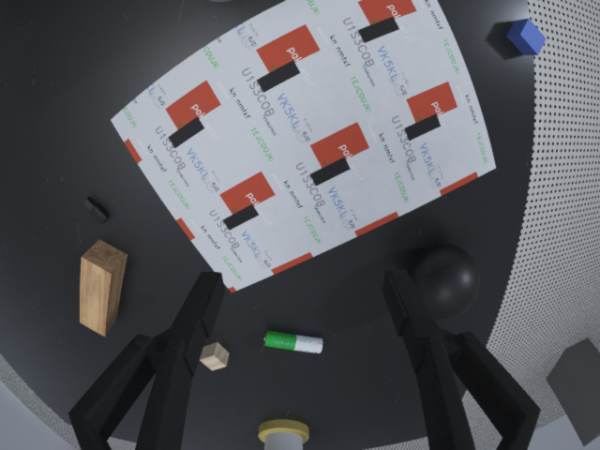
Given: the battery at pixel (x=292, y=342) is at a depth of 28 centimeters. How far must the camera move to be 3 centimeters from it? 25 centimeters.
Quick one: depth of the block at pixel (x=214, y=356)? 28.1 centimeters.
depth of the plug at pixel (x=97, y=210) 22 centimeters.
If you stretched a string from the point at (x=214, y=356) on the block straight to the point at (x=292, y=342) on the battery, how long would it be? 8.5 centimeters.
